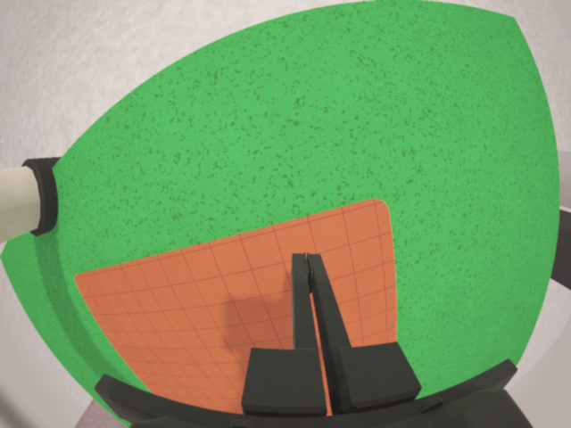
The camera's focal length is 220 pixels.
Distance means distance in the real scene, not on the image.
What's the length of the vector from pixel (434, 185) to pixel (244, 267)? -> about 164 mm
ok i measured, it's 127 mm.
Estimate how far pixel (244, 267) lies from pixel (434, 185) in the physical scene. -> 127 mm
